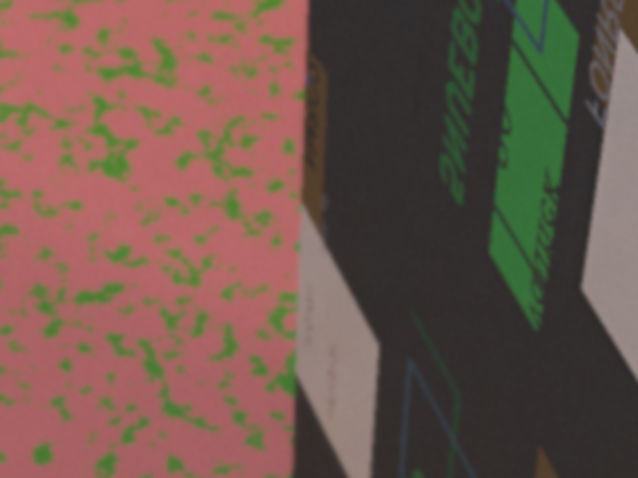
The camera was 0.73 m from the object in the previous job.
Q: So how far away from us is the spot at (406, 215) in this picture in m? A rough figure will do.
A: 0.29
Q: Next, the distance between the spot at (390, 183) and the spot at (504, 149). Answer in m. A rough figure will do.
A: 0.04
